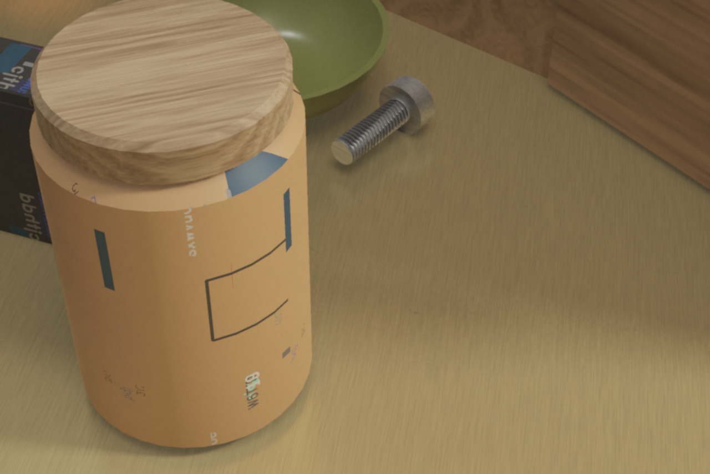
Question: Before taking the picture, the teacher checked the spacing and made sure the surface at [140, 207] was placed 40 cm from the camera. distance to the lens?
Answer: 40 cm

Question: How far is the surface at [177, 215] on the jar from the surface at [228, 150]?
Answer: approximately 3 cm

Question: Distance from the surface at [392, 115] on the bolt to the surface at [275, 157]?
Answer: approximately 20 cm

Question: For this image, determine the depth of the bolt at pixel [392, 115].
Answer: approximately 61 cm

